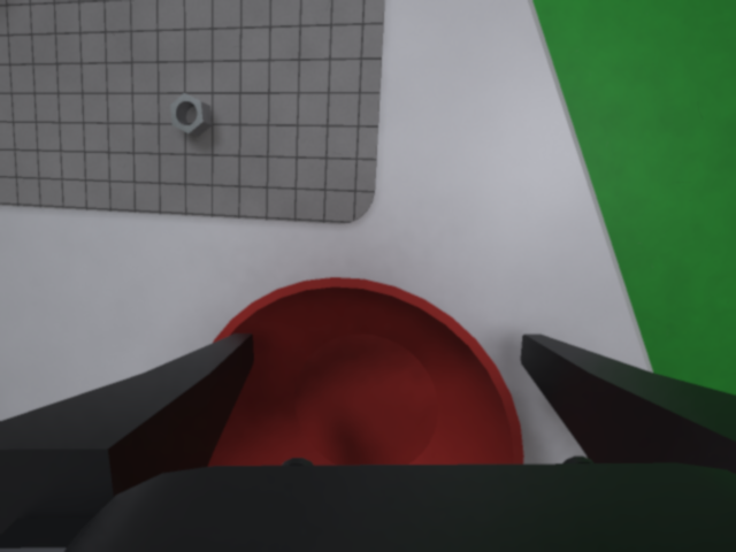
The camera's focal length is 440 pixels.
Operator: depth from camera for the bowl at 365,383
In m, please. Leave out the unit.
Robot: 0.168
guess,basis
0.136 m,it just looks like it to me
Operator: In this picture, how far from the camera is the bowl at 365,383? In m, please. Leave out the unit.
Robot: 0.168
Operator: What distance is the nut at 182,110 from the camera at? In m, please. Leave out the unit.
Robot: 0.169
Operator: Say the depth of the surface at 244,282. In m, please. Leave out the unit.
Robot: 0.177
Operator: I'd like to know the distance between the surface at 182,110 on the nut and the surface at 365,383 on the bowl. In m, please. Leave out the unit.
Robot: 0.126
